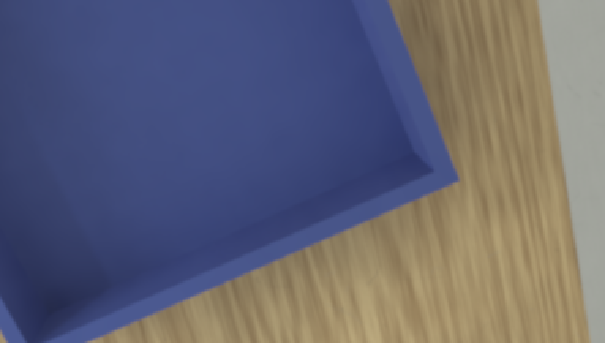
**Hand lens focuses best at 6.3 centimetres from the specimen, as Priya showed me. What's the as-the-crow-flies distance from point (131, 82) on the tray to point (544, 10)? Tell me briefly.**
Just about 89.3 centimetres.

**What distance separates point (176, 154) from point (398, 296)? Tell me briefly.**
11.6 centimetres or so.

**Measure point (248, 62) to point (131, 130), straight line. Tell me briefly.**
approx 5.5 centimetres

